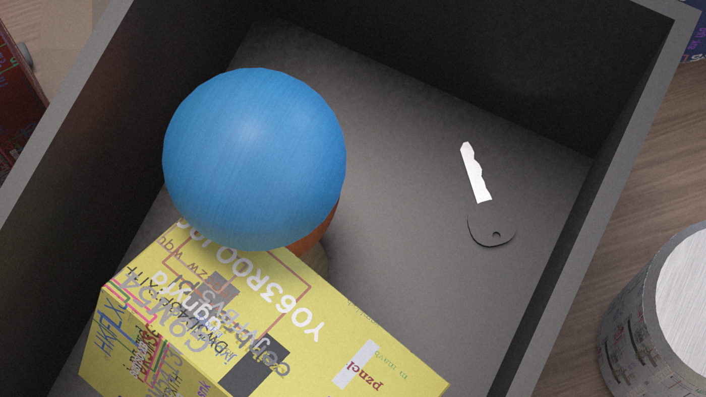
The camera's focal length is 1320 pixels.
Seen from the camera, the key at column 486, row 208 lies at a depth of 25 inches.
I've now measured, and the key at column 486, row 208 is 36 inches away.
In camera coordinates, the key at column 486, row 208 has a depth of 36 inches.
